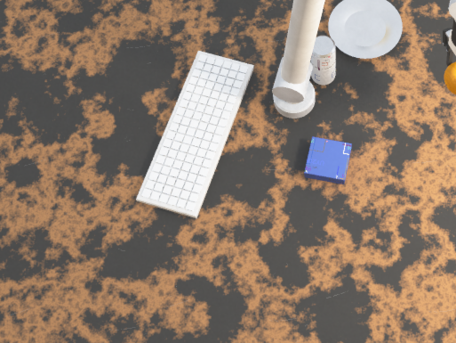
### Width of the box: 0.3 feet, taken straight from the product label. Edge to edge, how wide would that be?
0.3 feet

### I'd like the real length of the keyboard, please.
1.3 feet

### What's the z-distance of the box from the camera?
6.2 feet

